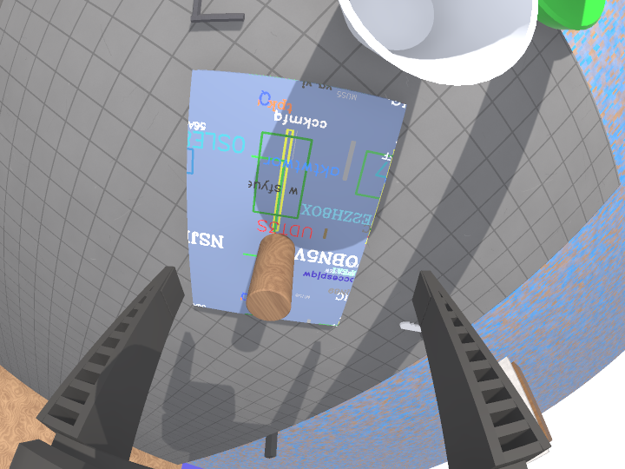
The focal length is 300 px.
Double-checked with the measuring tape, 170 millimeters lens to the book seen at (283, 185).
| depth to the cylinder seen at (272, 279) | 149 millimeters. |
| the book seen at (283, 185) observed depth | 170 millimeters. |
